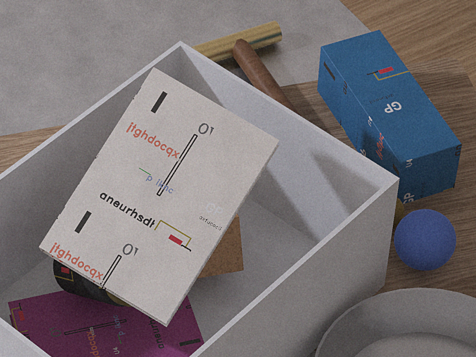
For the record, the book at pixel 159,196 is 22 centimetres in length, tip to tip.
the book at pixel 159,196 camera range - 172 centimetres
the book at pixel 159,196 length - 22 centimetres
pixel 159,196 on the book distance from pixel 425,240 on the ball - 31 centimetres
